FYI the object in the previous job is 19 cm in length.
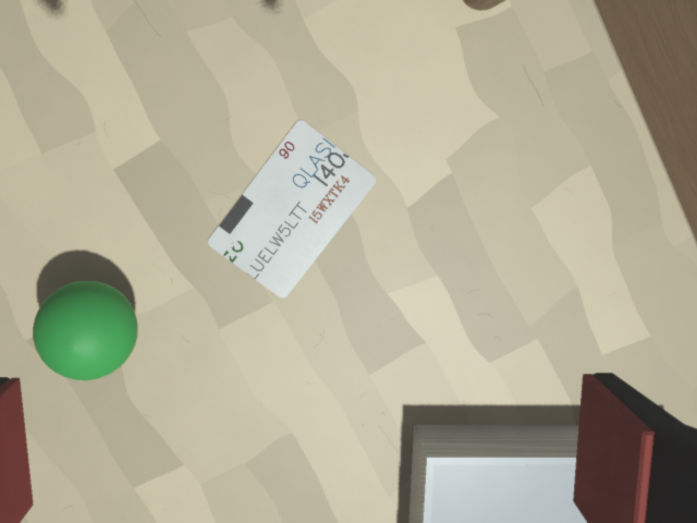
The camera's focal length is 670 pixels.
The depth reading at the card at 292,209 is 37 cm.
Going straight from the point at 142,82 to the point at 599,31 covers 24 cm.
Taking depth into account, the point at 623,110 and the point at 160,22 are 25 cm apart.
